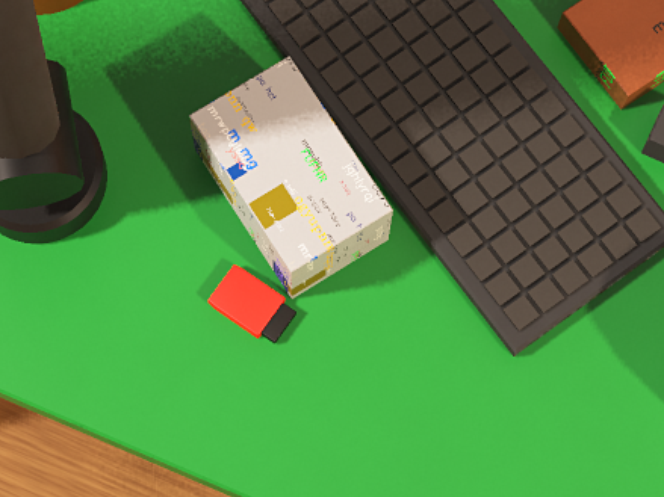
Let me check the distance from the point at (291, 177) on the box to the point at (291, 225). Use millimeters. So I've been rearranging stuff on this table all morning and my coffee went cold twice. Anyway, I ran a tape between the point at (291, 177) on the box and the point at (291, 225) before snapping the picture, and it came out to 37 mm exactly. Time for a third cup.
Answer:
37 mm
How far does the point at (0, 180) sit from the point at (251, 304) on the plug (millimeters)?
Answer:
230 mm
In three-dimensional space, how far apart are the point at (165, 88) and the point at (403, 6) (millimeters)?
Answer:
200 mm
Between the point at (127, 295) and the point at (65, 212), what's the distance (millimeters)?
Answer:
83 mm
